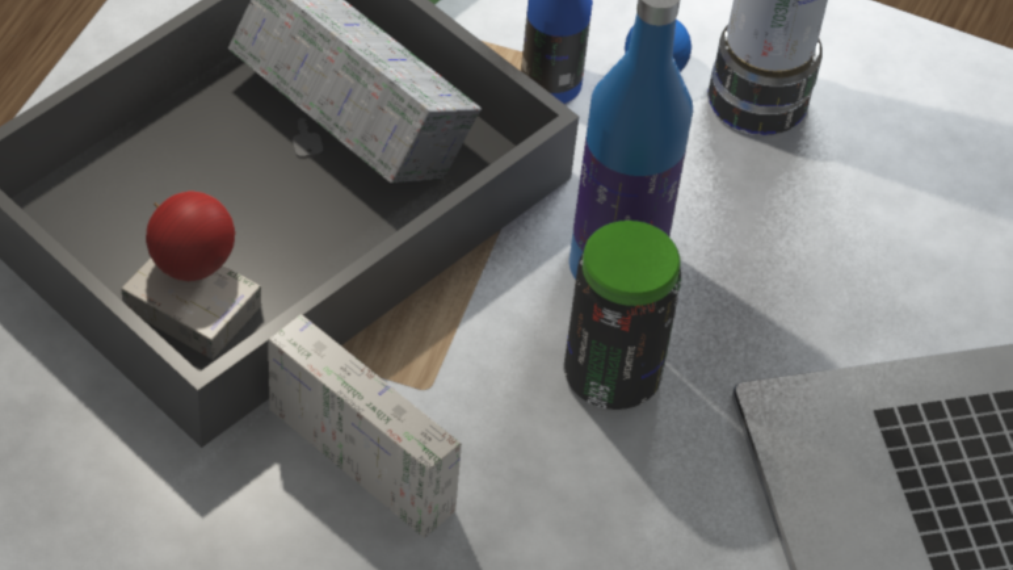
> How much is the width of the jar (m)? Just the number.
0.07
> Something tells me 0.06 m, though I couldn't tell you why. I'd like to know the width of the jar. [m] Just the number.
0.07
